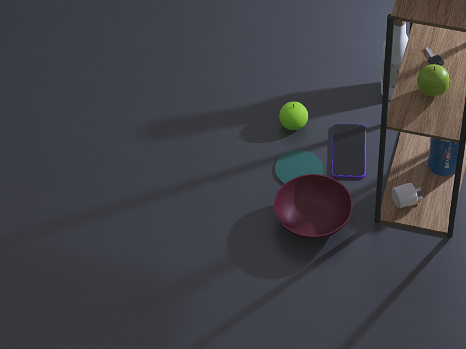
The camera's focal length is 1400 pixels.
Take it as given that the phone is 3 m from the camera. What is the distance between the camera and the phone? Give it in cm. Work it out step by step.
Distance: about 300.0 cm (as stated)
Answer: 300.0 cm
